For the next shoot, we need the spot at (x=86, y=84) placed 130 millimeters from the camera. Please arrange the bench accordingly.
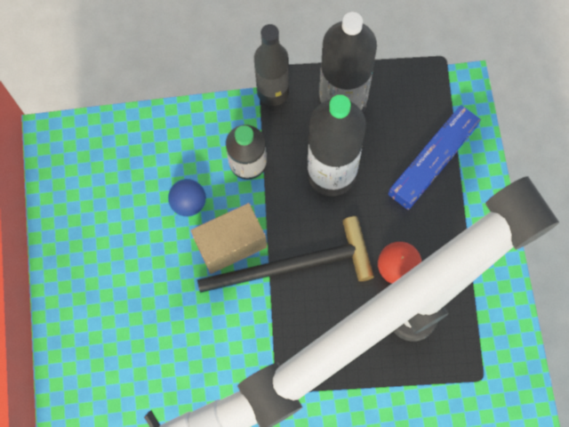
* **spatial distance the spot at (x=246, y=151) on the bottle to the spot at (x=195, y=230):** 159 millimeters
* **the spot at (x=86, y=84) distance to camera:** 2391 millimeters
